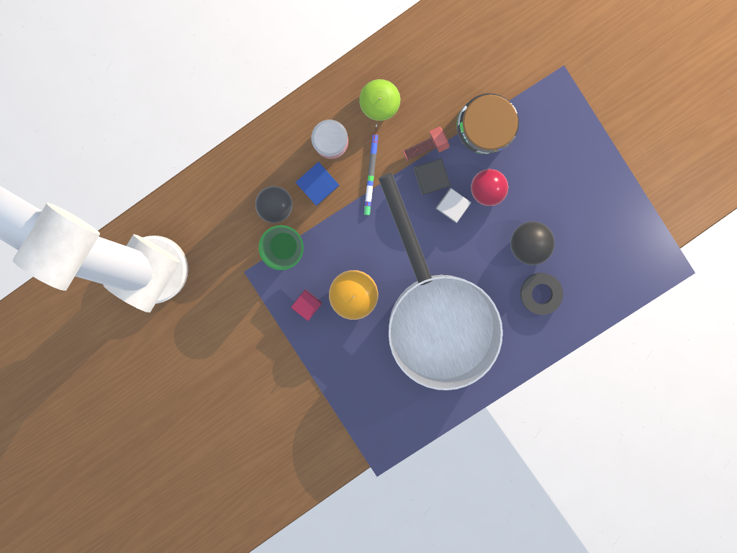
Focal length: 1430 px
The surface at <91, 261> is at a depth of 1.88 meters.
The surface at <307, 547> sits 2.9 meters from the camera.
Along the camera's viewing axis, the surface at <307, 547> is 2.9 meters out.
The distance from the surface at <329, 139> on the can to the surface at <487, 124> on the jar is 0.24 meters.
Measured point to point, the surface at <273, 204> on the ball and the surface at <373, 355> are 0.28 meters apart.
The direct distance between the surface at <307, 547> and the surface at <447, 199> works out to 1.01 meters.
